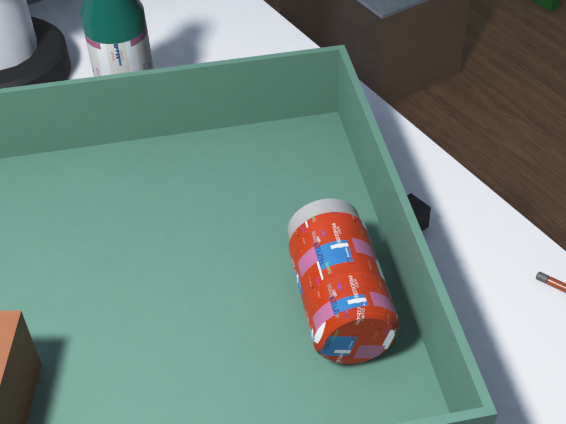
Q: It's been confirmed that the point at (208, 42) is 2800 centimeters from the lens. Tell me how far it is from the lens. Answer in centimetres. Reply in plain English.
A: 2800 centimeters can't be right. It looks like about 95.6 centimeters.
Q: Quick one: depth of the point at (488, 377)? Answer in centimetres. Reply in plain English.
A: Close to 64.2 centimeters.
